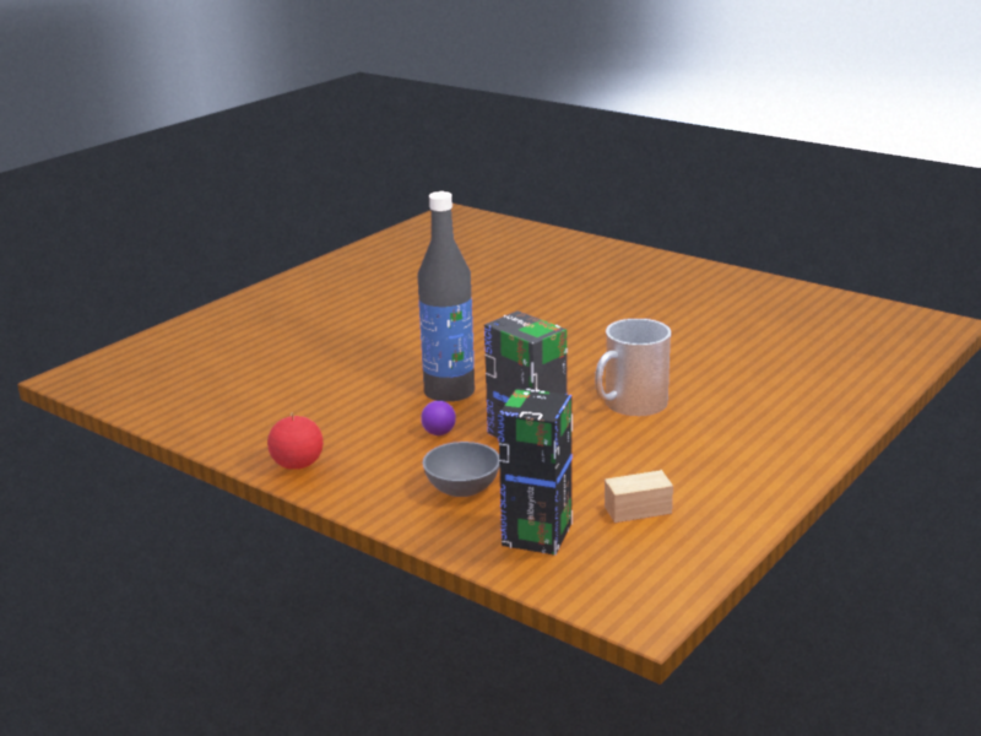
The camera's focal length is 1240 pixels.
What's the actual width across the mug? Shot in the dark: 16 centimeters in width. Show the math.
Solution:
Depth ≈ 173.1 cm
Endpoints: (598, 365), (669, 368)
Size in the image = √((669 - 598)² + (368 - 365)²) = 71 px
True size = depth · size in the image / focal length = 173.1 · 71 / 1240 = 9.9 cm
